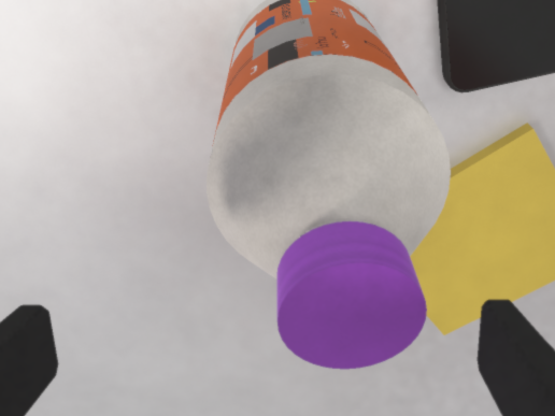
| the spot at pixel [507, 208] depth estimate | 0.269 meters |
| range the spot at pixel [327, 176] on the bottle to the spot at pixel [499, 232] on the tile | 0.203 meters |
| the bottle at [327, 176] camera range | 0.111 meters |
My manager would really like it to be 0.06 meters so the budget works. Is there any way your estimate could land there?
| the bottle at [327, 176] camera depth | 0.111 meters |
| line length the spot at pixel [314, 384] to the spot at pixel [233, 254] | 0.131 meters |
